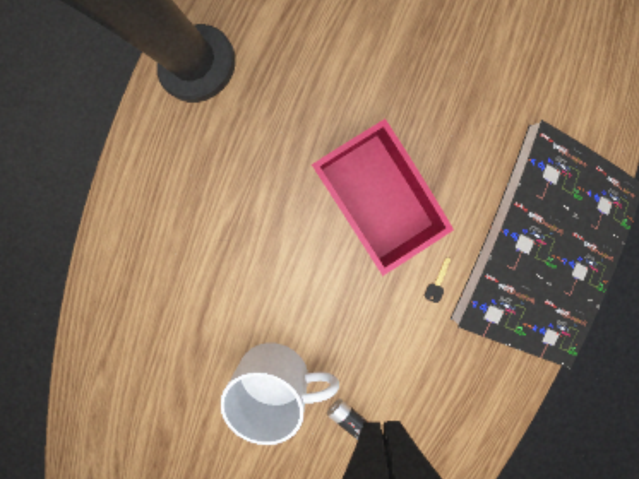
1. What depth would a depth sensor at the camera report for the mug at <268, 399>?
0.462 m
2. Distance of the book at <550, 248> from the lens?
0.405 m
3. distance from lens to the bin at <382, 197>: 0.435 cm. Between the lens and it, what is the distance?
About 0.435 m, going by the photo. Is 0.435 cm a typo?
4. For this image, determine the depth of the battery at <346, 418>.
0.439 m
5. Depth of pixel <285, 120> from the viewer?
0.434 m
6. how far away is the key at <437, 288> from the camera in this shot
0.443 m
